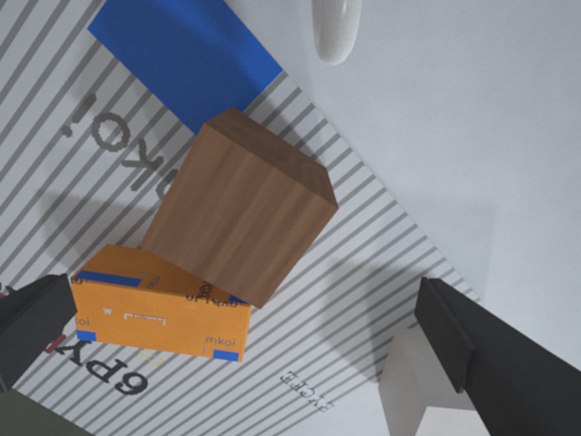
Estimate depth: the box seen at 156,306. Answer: 6 inches
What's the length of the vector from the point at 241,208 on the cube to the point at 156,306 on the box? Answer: 3 inches
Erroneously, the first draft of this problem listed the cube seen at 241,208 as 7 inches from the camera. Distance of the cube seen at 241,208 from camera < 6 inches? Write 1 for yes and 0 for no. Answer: 1
